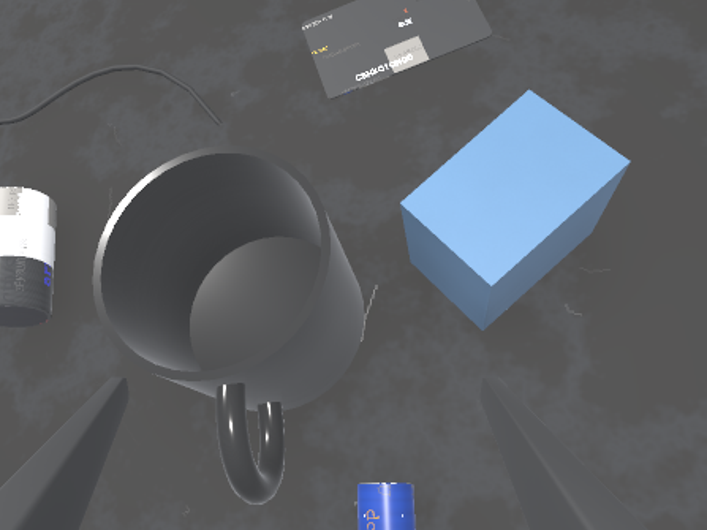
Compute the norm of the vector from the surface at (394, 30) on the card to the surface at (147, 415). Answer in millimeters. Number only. 225
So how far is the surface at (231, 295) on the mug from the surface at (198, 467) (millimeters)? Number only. 77
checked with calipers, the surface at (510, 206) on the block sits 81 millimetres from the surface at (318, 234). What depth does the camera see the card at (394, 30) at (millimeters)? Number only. 302
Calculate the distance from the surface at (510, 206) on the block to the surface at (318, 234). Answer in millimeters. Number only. 81
